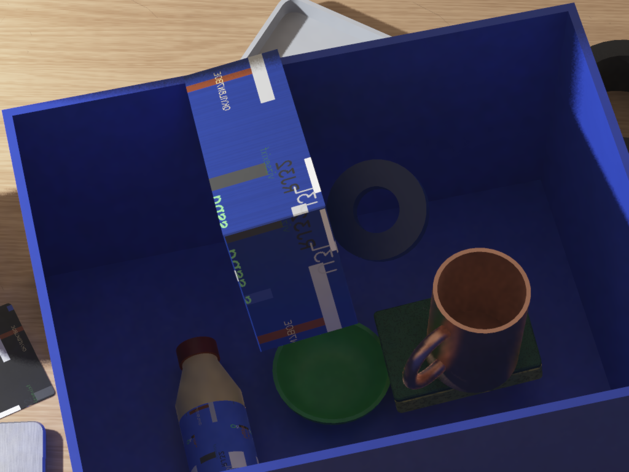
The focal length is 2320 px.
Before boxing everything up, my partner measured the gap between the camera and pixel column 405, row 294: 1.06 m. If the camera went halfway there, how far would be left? 0.53 m.
